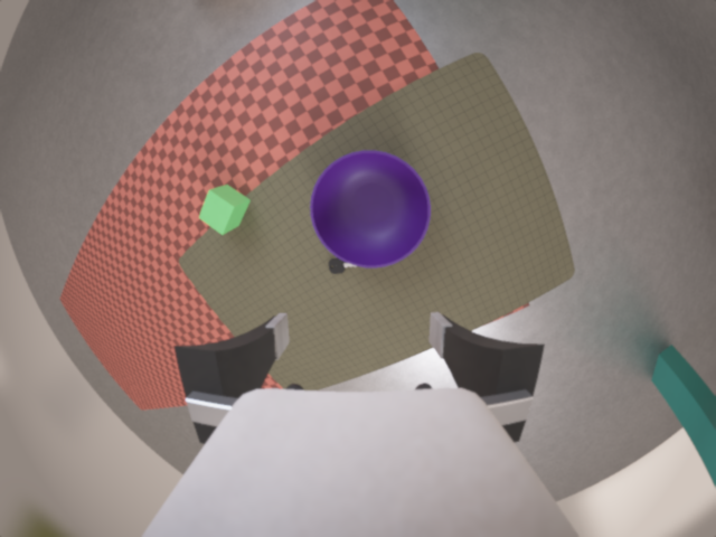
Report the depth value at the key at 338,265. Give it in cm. 39.6 centimeters.
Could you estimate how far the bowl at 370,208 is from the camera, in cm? 35.6 centimeters.
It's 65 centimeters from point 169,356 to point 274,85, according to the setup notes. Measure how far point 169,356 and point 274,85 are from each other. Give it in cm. 65 centimeters.
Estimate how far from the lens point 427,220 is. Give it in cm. 30.4 centimeters.
